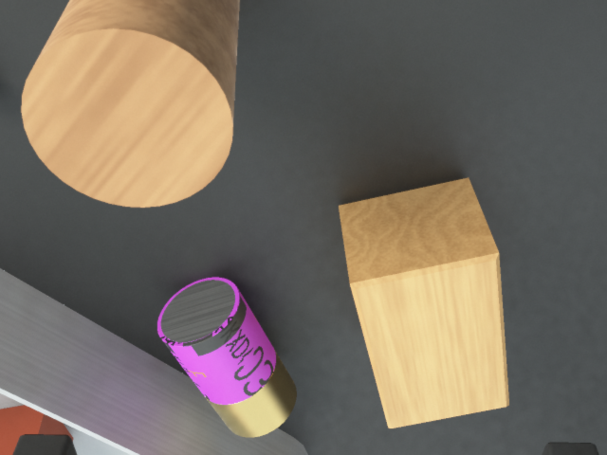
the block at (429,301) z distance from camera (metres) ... 0.222
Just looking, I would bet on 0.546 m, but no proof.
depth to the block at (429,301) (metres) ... 0.222
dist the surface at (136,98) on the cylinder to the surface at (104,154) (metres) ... 0.015
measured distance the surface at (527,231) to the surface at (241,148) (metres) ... 0.114
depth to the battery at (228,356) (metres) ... 0.251
